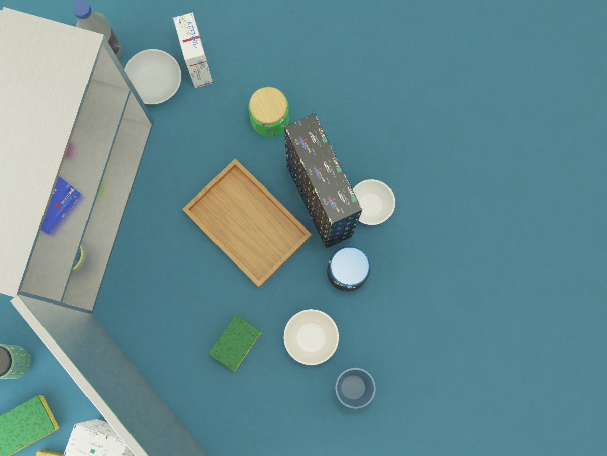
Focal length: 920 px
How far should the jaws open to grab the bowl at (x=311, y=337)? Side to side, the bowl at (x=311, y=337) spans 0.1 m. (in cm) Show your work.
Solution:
Physical span = 10.0 cm, as given
Answer: 10.0 cm
